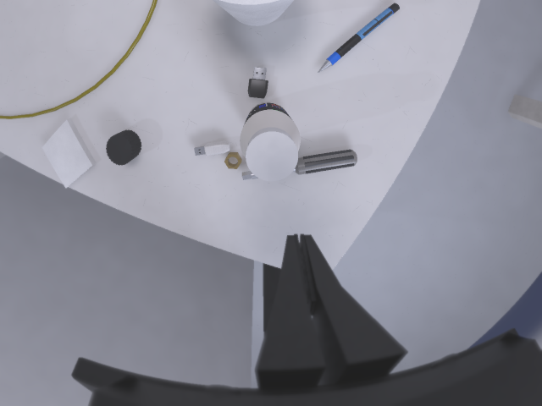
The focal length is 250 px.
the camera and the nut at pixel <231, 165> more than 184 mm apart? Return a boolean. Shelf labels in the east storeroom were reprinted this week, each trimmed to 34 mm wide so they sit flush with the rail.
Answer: True
